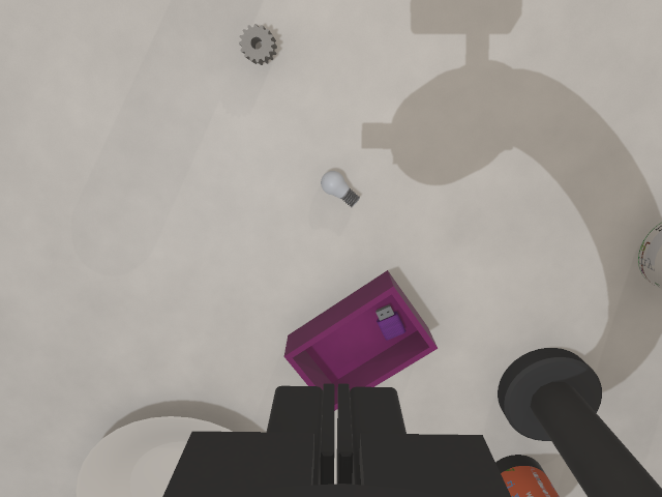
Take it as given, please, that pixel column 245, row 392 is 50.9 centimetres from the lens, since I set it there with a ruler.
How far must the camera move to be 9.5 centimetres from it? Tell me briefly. That comes to 41.4 centimetres.
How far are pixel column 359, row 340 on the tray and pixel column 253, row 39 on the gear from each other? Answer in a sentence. The straight-line distance between pixel column 359, row 340 on the tray and pixel column 253, row 39 on the gear is 31.1 centimetres.
